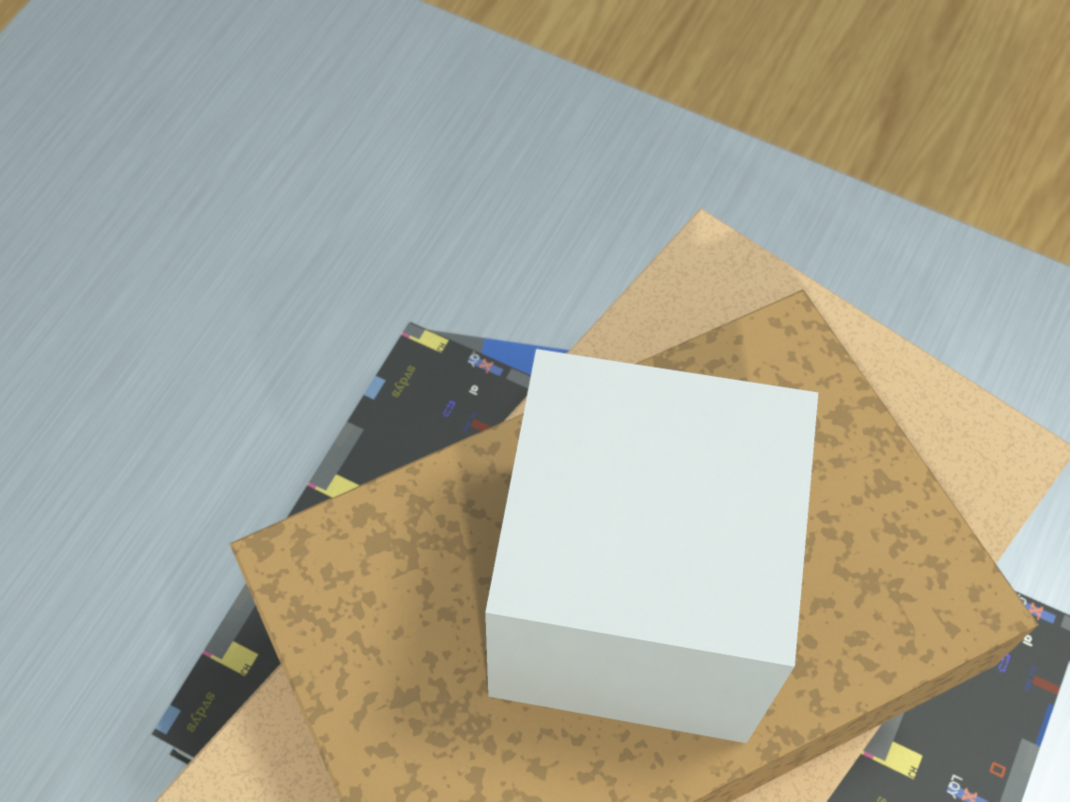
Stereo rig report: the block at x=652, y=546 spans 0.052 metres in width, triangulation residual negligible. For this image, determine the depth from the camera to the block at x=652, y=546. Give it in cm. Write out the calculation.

Actual span = 5.2 cm (from the question)
Edges: (502, 524), (802, 570)
Apparent span = √((802 - 502)² + (570 - 524)²) = 304 px
Focal length ≈ 1410 px
Depth = focal length × actual span / apparent span = 1410 × 5.2 / 304 = 24.1 cm
